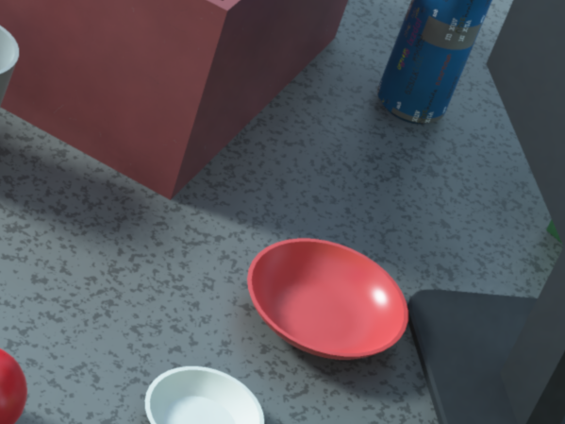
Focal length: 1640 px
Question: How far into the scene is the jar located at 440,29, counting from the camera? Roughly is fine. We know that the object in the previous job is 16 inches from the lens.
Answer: 51 inches

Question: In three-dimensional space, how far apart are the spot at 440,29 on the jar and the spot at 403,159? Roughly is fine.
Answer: 4 inches

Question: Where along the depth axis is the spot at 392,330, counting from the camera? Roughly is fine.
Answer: 45 inches

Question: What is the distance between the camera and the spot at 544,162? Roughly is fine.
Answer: 46 inches

